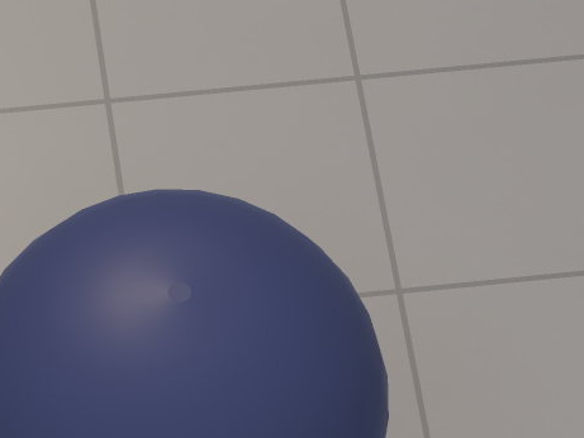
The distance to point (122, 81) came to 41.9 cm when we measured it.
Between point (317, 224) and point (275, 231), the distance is 4.7 cm.
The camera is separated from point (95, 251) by 35.7 cm.
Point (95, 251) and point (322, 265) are 2.4 cm apart.
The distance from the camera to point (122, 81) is 41.9 cm.
